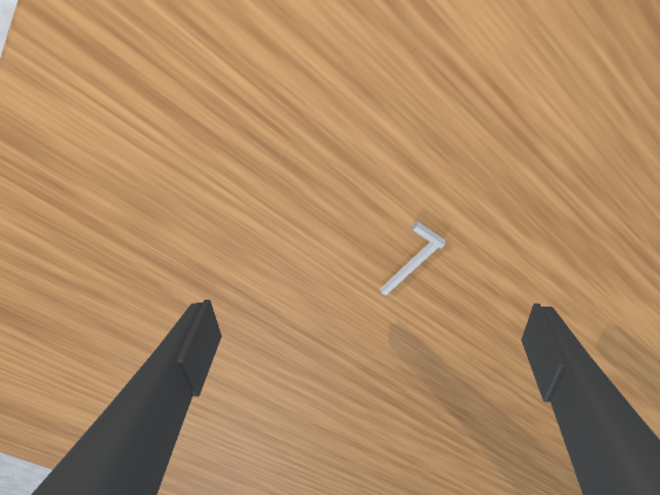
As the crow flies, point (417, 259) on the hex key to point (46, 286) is 17.6 cm.
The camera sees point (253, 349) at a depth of 22.3 cm.
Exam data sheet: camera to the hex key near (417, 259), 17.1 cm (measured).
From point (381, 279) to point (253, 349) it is 8.4 cm.
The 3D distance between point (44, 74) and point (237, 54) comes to 6.6 cm.
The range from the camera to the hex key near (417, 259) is 17.1 cm.
